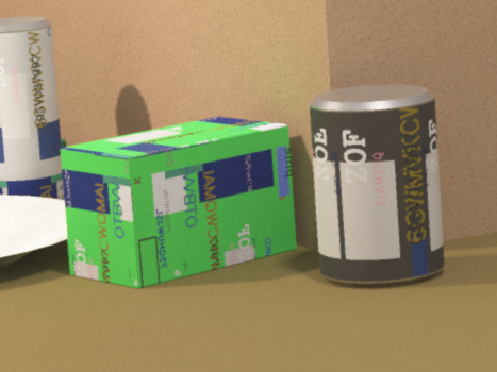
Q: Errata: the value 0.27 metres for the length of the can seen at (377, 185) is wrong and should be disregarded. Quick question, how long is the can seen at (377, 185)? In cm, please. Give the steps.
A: Distance ≈ 157.7 cm
Opposite edges: (371, 85), (383, 287)
Apparent size = √((383 − 371)² + (287 − 85)²) = 202 px
Focal length ≈ 2690 px
True size = distance × apparent size ÷ focal length = 157.7 × 202 ÷ 2690 = 11.8 cm
